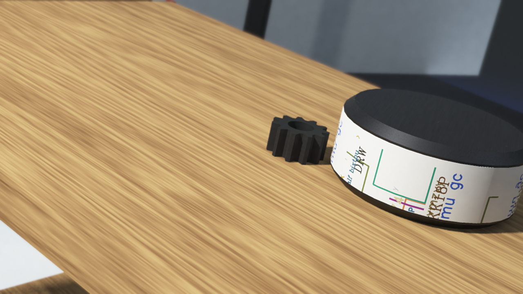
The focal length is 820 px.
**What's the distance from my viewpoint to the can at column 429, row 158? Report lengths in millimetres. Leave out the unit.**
325

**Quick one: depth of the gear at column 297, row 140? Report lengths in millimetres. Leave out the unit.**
371

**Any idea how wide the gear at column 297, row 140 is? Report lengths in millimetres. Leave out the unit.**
27

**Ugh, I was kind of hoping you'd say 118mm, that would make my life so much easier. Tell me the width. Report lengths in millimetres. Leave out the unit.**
27

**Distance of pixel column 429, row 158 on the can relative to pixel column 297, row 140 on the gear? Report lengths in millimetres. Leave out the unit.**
69

